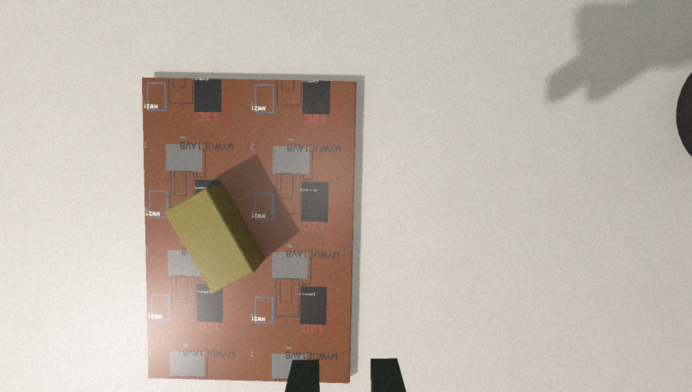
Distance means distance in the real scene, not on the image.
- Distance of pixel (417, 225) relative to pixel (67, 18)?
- 28.3 centimeters
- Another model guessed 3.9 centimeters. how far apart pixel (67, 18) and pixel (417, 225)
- 28.3 centimeters
